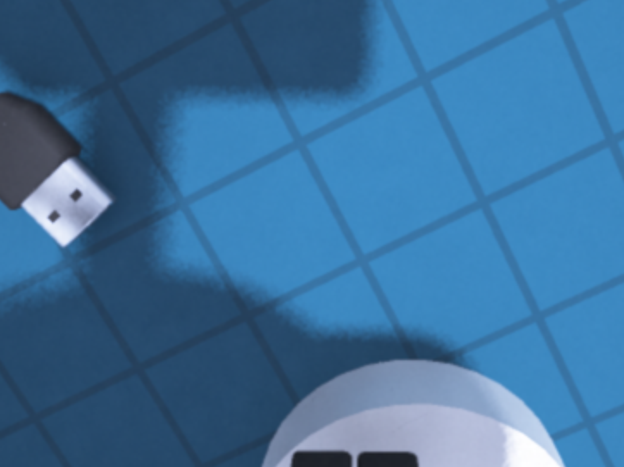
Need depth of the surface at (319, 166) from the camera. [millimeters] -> approximately 134 millimeters
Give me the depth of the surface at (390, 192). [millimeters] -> approximately 135 millimeters
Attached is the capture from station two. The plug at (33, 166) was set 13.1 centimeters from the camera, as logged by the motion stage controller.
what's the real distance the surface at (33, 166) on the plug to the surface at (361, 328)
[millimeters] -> approximately 73 millimeters
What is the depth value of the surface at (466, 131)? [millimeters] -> approximately 130 millimeters
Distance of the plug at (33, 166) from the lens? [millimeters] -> 131 millimeters
